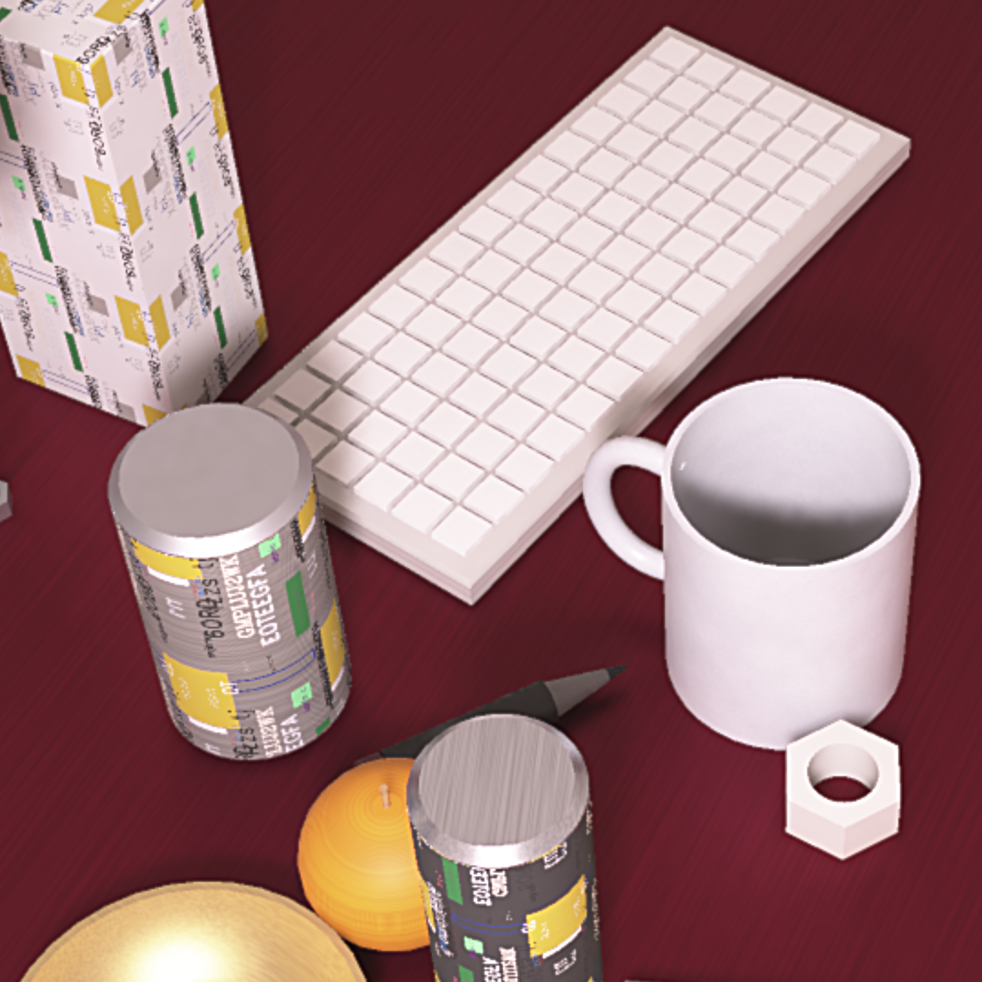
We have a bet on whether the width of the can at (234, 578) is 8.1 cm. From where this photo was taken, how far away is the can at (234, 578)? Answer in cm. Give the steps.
Physical span ≈ 6.4 cm
Opposite edges: (139, 605), (330, 557)
Apparent span = √((330 - 139)² + (605 - 557)²) = 197 px
Focal length ≈ 2550 px
Depth = focal length · physical span / apparent span = 2550 · 6.4 / 197 = 82.8 cm
